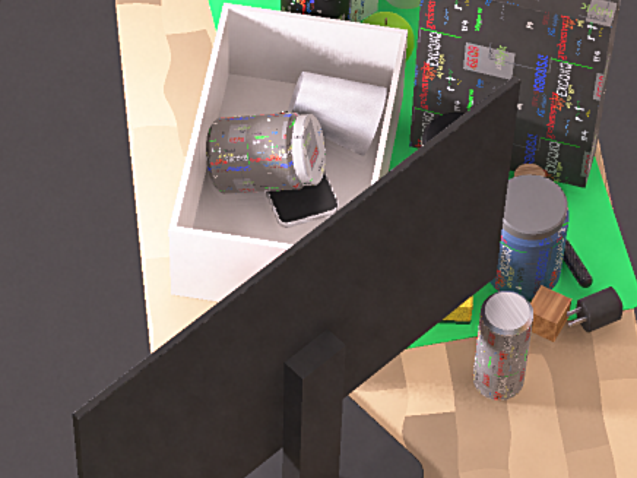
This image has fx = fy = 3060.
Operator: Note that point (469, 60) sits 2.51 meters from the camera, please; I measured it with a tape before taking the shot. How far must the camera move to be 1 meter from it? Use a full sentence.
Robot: It works out to 1.51 meters.
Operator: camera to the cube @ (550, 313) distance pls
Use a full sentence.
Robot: The cube @ (550, 313) has a depth from the camera of 2.51 meters.
